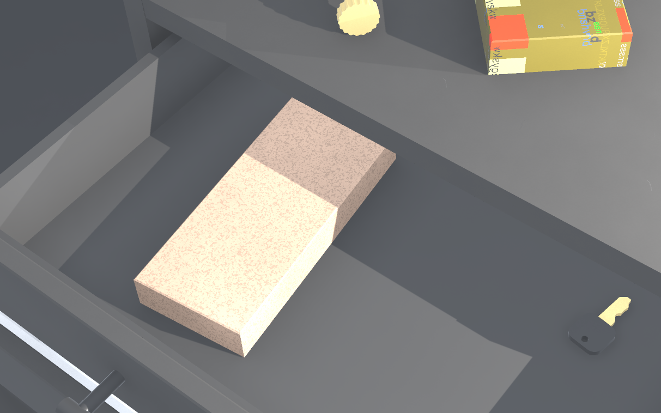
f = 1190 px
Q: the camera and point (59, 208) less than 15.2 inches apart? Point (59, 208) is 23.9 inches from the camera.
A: no
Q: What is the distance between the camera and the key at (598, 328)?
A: 21.6 inches
